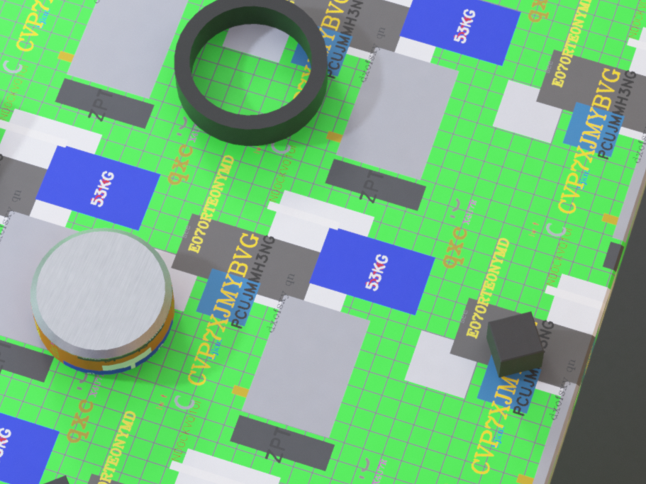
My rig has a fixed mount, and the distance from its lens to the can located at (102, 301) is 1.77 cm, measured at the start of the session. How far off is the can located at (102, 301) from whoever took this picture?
1.77 cm can't be right. It looks like about 1.77 meters.

